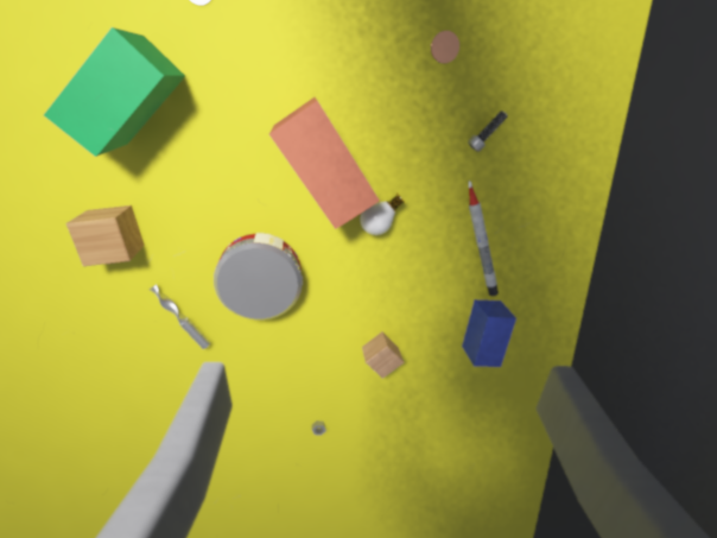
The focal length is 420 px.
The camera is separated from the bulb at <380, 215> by 40 cm.
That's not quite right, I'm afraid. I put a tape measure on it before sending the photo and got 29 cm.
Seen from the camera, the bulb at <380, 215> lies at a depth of 29 cm.
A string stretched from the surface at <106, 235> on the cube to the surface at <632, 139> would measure 55 cm.
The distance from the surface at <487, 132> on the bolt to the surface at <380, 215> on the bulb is 9 cm.
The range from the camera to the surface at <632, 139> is 49 cm.
